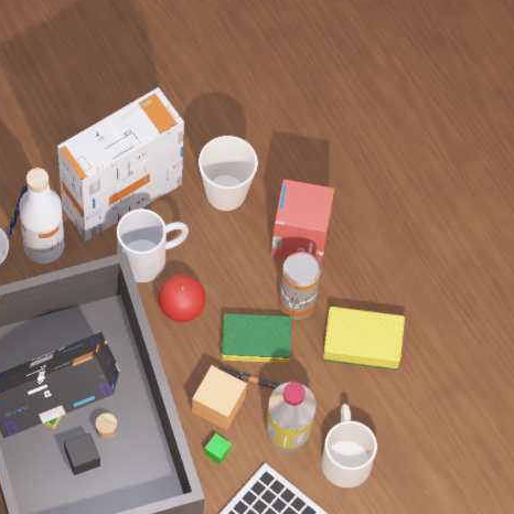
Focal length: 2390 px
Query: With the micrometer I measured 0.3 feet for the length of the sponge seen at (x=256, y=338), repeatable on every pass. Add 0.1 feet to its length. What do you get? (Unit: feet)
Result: 0.4 feet.
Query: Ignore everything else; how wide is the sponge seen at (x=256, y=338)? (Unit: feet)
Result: Roughly 0.2 feet.
